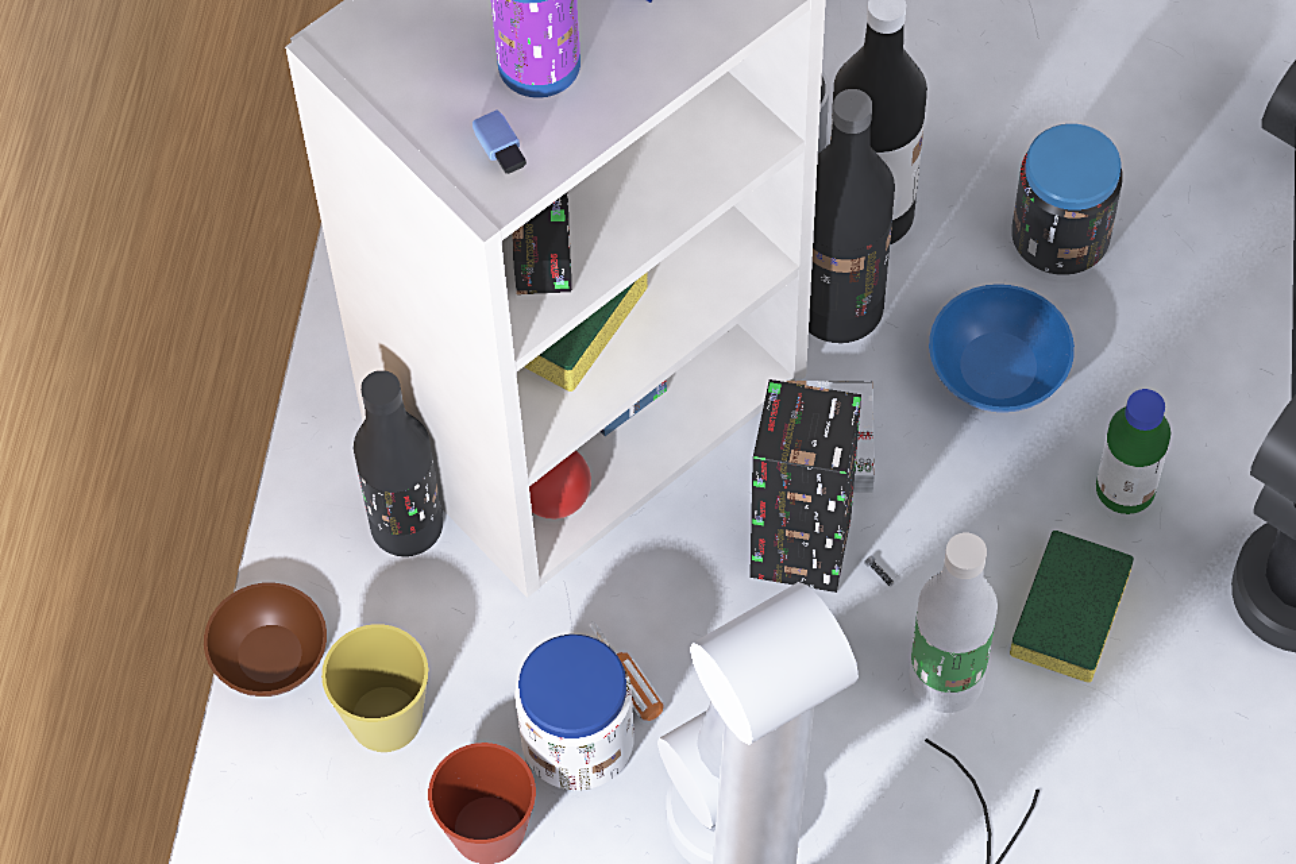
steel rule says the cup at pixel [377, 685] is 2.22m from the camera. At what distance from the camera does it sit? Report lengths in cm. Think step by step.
Depth = 222.0 cm (given)
There's nothing to calculate: the depth is 222.0 cm.
